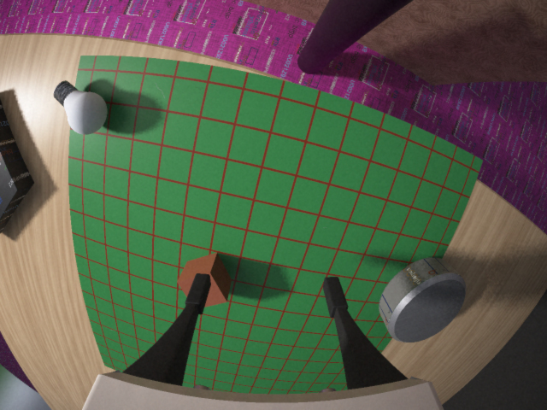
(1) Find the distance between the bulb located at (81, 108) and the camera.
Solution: 0.128 m
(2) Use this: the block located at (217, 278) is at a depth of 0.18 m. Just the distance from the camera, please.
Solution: 0.18 m
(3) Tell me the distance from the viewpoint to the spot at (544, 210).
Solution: 1.017 m
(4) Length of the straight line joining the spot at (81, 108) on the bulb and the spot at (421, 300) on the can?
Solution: 0.292 m
